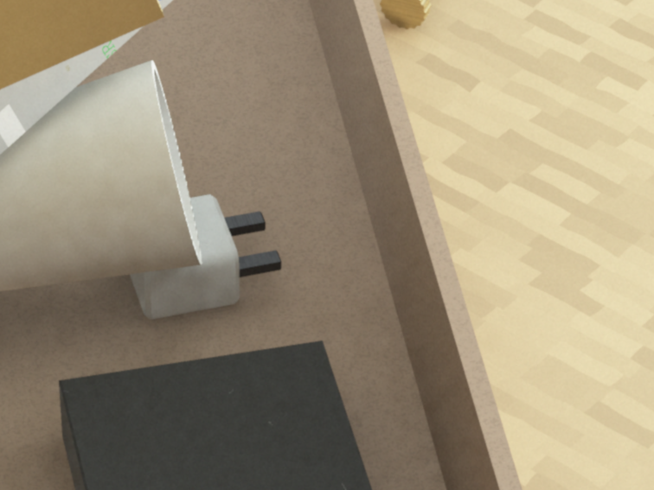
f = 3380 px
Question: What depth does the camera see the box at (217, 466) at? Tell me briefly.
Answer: I'd estimate 109.8 centimetres.

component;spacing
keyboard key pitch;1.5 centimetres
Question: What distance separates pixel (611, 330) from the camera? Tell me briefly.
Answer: Depth: 119.3 centimetres.

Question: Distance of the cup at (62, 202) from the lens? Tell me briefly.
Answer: I'd say 112.9 centimetres.

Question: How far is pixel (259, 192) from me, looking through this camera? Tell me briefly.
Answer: Approximately 124.4 centimetres.

